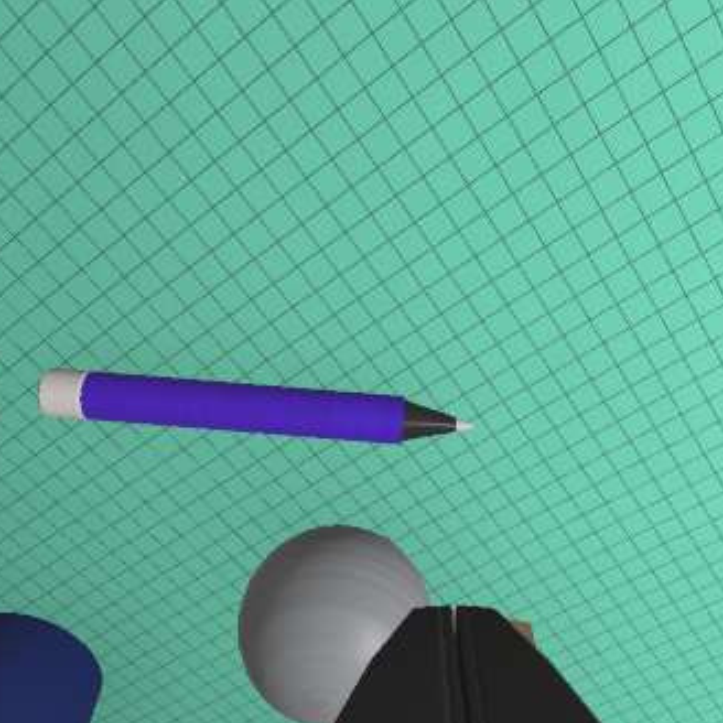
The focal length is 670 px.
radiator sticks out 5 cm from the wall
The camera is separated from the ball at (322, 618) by 19 cm.
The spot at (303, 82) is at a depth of 18 cm.
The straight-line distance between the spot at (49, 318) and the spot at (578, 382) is 16 cm.
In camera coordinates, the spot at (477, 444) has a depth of 22 cm.
